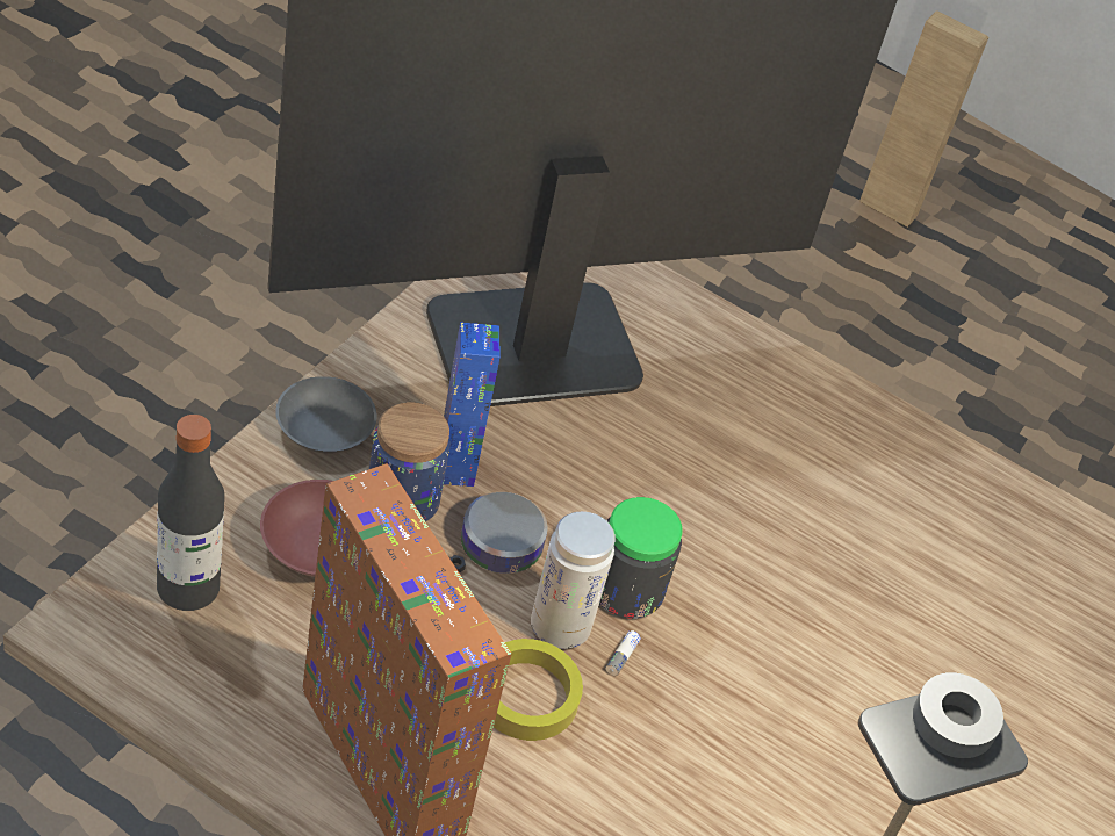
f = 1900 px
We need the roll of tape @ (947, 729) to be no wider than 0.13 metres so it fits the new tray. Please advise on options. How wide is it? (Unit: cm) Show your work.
Depth ≈ 147.5 cm
Edge pixels: (920, 694), (996, 737)
Apparent size = √((996 − 920)² + (737 − 694)²) = 87 px
Real size = depth × apparent size ÷ focal length = 147.5 × 87 ÷ 1900 = 6.8 cm
